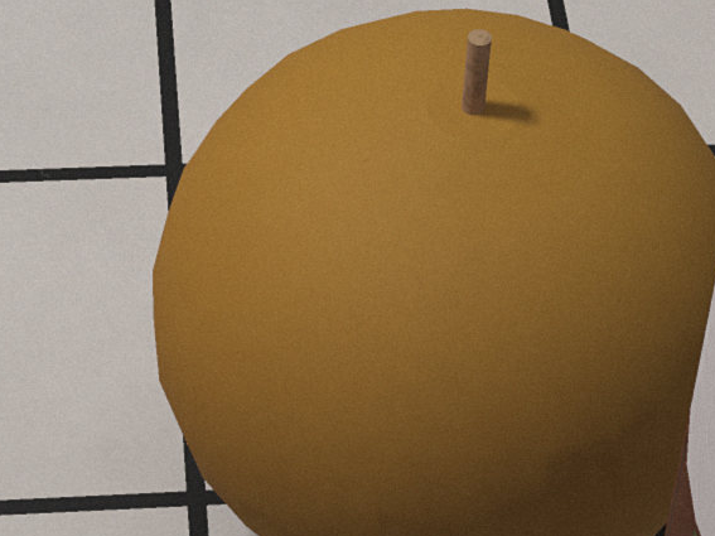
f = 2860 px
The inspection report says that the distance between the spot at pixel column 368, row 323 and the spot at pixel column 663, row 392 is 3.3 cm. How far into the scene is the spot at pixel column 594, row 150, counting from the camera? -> Depth: 30.4 cm.
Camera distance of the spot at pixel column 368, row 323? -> 29.6 cm from the camera.
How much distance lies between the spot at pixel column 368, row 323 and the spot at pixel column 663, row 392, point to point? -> I get 3.3 cm.
